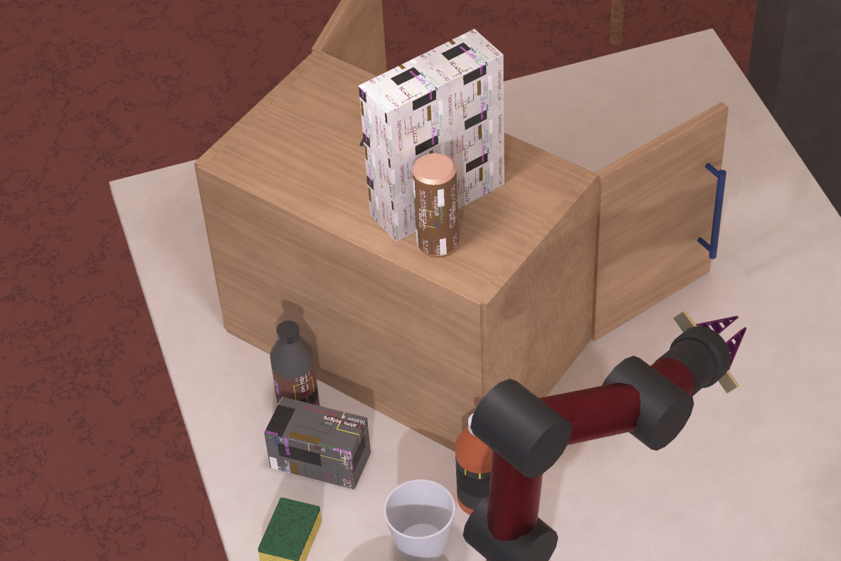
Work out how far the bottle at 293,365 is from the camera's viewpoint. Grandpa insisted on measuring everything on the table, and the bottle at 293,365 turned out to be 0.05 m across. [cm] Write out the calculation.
Physical size = 5.0 cm (from the question)
Edge pixels: (272, 367), (313, 361)
Size in pixels = sqrt((313 - 272)^2 + (367 - 361)^2) = 41 px
Focal length: about 1840 px
Distance = focal length * physical size / size in pixels = 1840 * 5.0 / 41 = 224.4 cm
